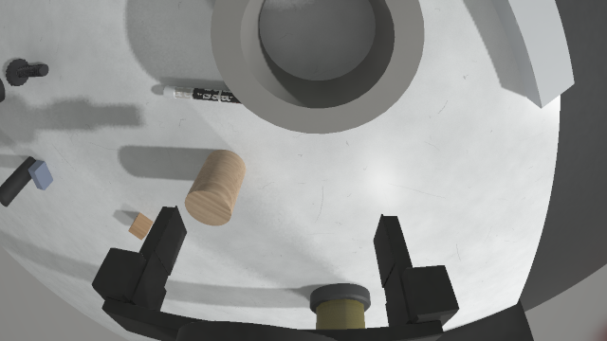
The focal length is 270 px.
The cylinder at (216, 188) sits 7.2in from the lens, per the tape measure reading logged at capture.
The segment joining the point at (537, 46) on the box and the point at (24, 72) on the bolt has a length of 17.1in.
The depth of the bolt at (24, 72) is 5.8in.
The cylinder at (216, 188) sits 7.2in from the camera.
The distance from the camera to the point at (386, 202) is 9.7in.
